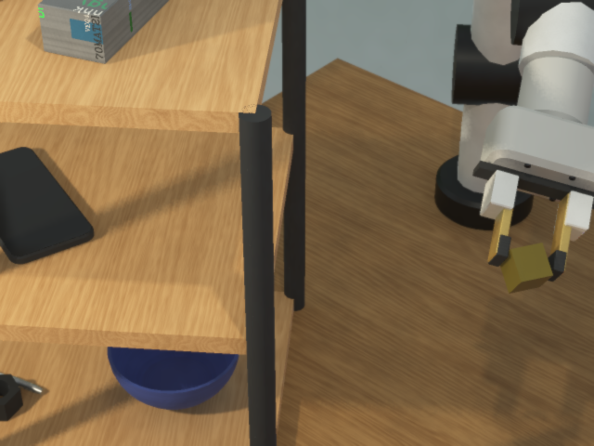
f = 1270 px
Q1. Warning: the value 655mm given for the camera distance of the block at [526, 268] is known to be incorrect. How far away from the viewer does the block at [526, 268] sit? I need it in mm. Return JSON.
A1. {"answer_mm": 898}

